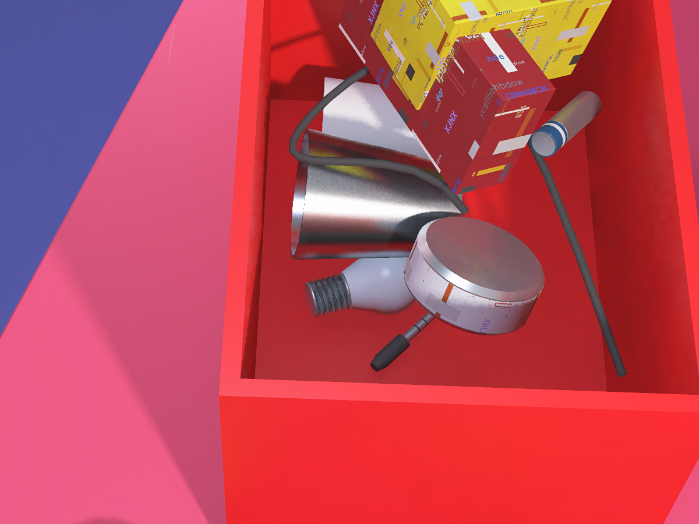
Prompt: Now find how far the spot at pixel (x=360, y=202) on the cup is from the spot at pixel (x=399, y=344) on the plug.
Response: 0.116 metres.

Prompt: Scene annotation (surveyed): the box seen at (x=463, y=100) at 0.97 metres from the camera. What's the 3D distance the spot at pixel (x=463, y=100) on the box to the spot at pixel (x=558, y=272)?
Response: 0.237 metres.

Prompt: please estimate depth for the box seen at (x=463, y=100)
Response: 0.97 metres.

